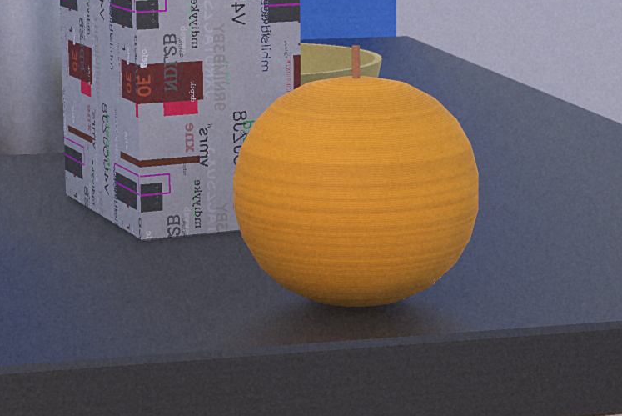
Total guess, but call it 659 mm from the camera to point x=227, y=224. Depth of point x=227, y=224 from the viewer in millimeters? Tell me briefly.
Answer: Measured from the camera, point x=227, y=224 is 736 mm away.
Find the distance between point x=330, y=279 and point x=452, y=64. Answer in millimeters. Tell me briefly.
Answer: The distance from point x=330, y=279 to point x=452, y=64 is 609 mm.
